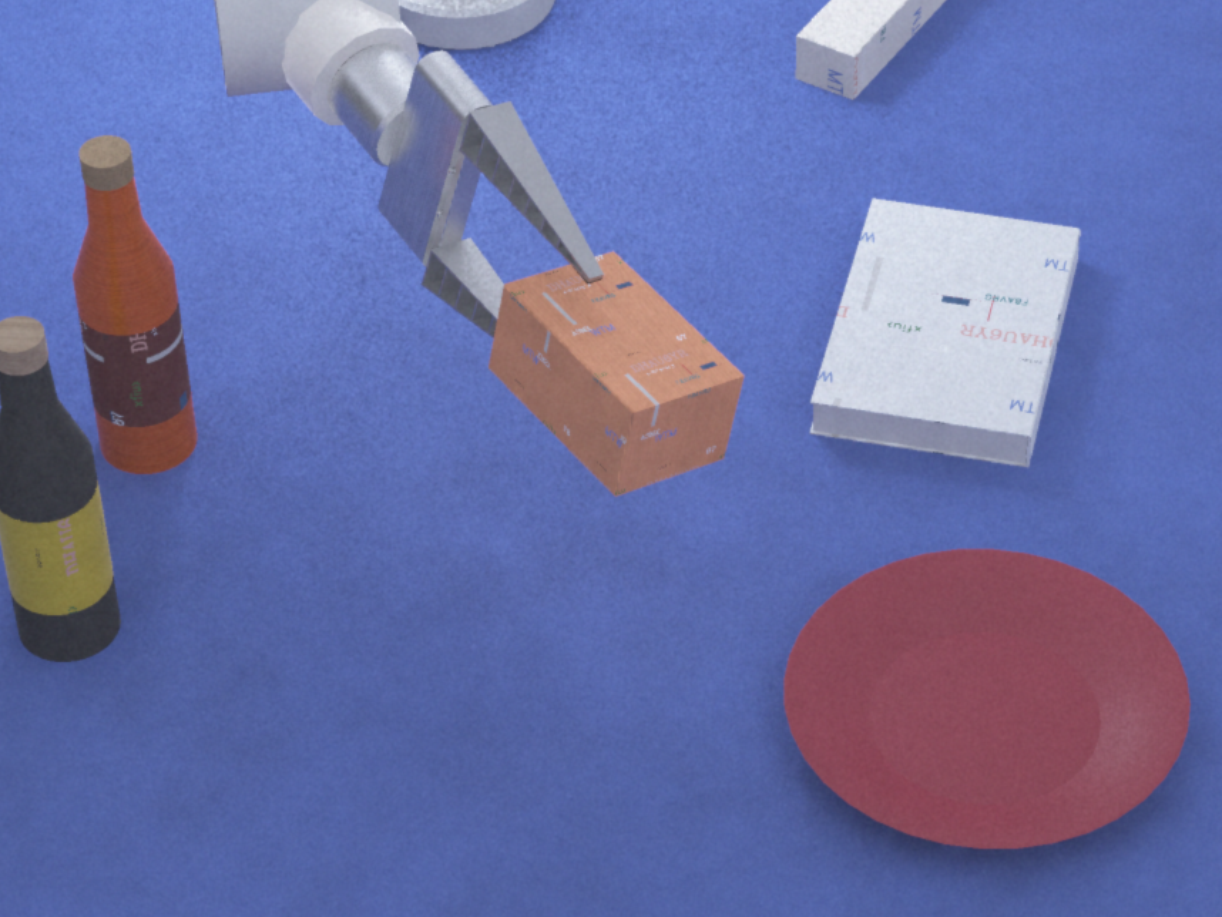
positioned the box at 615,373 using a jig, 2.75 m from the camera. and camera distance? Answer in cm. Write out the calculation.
Distance from the camera = 275.0 cm (given)
Answer: 275.0 cm
